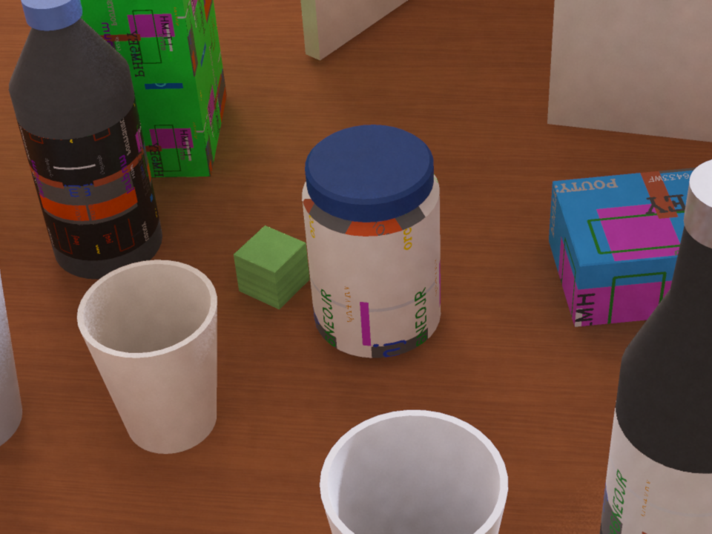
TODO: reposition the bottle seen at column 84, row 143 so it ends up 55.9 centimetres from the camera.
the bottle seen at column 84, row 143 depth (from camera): 70 centimetres
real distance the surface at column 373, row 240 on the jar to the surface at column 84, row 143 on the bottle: 17.5 centimetres
